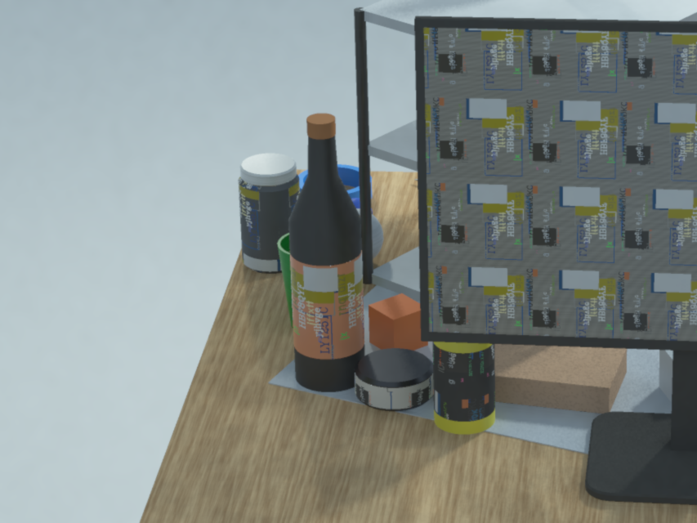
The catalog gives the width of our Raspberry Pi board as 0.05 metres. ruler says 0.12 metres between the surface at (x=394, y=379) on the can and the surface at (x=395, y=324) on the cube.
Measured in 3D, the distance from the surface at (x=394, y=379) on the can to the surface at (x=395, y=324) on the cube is 0.12 metres.
